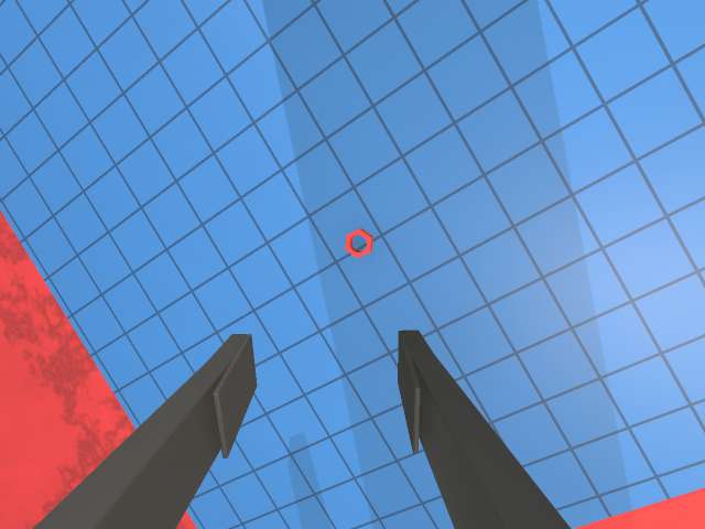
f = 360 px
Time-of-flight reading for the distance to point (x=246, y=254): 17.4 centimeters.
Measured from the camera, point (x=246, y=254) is 17.4 centimeters away.
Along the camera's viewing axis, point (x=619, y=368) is 14.9 centimeters out.
